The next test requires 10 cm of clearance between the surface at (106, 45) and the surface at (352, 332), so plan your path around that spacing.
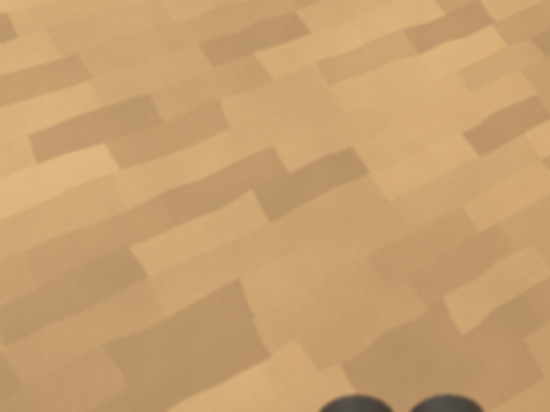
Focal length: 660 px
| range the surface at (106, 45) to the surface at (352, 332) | 9 cm |
